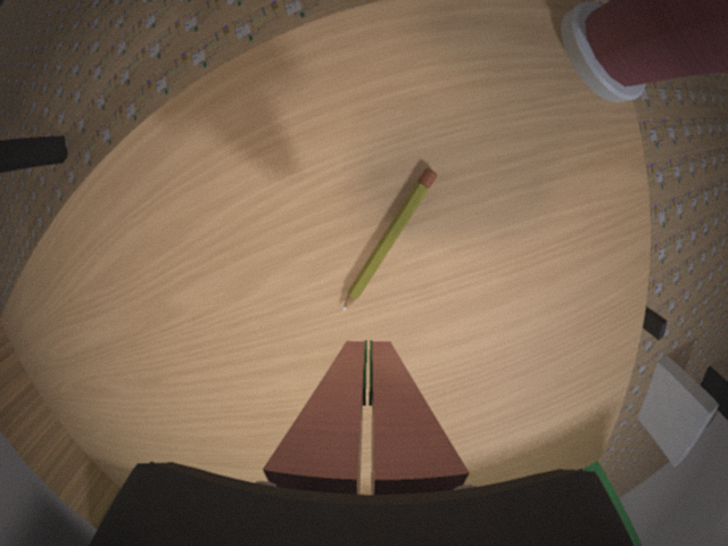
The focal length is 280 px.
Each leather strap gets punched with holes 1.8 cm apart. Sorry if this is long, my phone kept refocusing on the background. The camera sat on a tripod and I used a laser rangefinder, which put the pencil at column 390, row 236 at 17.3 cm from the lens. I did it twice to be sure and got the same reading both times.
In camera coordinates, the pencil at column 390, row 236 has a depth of 17.3 cm.
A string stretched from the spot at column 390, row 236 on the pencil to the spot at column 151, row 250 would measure 19.5 cm.
